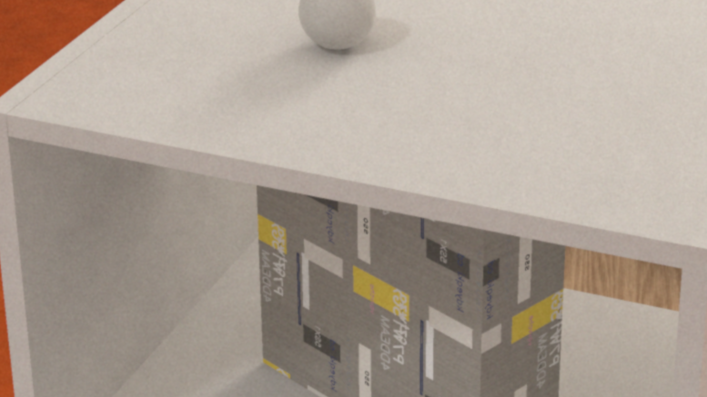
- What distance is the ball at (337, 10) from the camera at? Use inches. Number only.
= 40
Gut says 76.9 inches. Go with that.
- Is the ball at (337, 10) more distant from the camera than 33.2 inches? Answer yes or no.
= Yes
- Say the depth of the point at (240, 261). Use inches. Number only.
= 50.2
